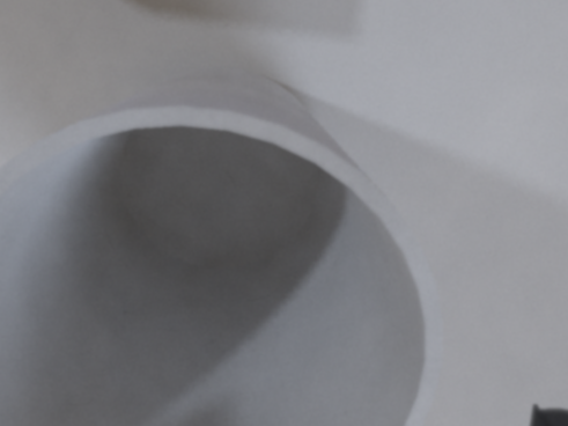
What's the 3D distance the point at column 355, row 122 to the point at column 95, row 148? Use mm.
75
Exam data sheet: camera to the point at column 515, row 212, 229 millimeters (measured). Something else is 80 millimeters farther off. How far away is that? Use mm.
309
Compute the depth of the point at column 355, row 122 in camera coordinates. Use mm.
218
